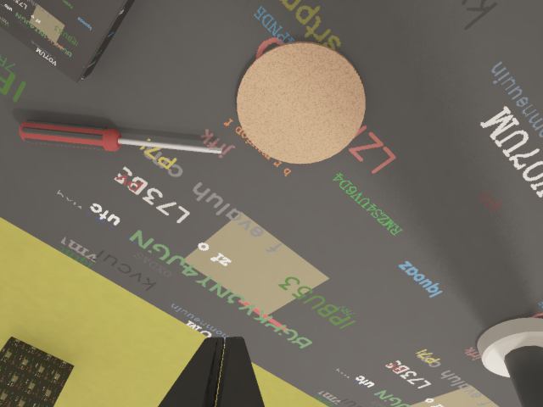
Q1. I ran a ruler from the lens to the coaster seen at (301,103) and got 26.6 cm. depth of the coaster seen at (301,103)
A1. 26.6 cm

